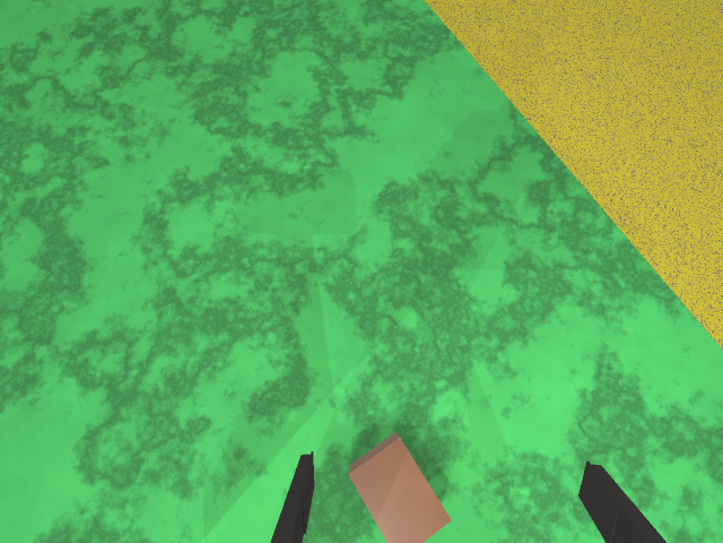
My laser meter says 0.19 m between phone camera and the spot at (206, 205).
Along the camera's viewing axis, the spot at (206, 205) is 0.19 m out.
